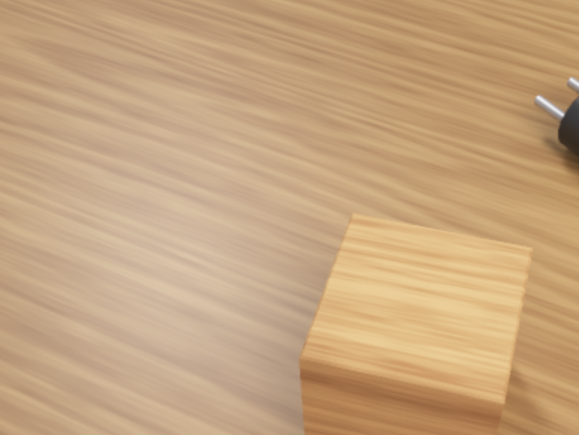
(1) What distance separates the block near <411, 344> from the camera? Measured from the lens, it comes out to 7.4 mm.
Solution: About 237 mm, going by the photo. Is 7.4 mm a typo?
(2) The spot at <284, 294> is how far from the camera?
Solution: 320 mm
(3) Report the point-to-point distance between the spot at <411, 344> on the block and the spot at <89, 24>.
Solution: 263 mm
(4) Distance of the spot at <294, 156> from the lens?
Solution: 368 mm
